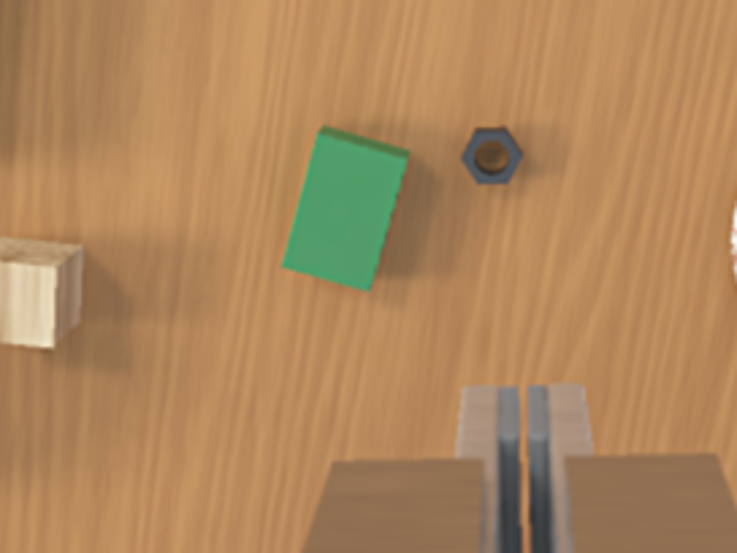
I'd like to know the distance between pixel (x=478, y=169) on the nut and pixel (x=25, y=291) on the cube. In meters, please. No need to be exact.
0.14
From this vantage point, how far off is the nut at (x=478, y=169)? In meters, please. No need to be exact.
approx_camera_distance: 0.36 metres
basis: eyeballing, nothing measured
0.37
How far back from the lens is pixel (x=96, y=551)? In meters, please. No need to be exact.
0.43
